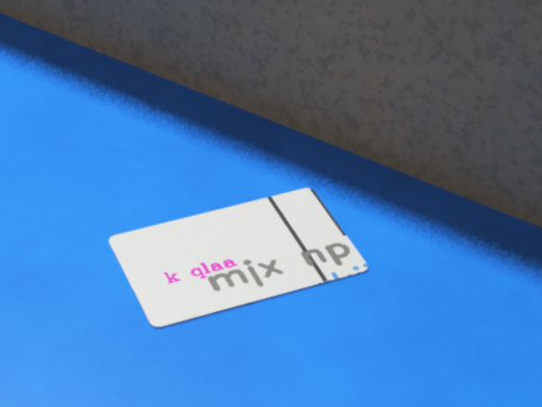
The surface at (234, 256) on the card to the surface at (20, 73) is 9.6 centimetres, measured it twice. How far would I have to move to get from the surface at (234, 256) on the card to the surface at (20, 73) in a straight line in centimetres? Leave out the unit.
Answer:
9.6
